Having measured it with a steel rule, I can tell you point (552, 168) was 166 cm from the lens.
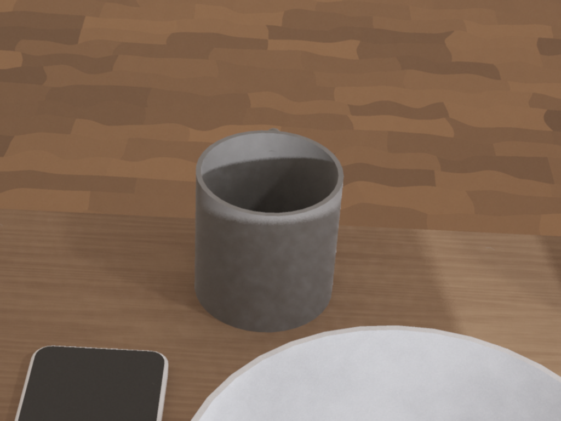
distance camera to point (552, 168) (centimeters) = 166
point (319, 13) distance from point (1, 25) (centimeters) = 50
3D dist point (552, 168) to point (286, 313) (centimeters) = 114
